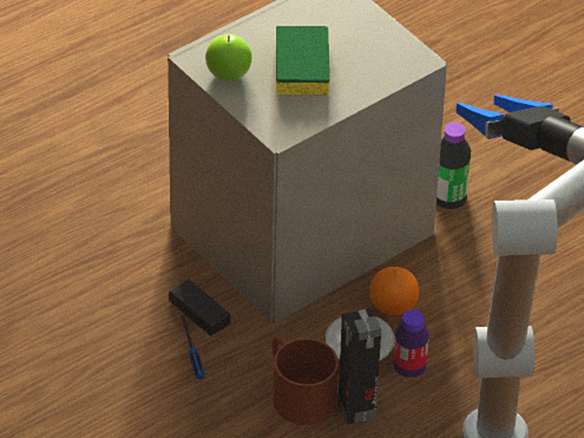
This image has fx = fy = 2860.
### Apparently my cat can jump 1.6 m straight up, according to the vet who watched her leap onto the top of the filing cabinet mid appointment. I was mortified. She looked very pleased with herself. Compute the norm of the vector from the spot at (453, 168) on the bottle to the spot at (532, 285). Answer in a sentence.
The Euclidean distance from the spot at (453, 168) on the bottle to the spot at (532, 285) measures 0.58 m.

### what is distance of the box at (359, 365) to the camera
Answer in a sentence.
The camera sees the box at (359, 365) at a depth of 3.81 m.

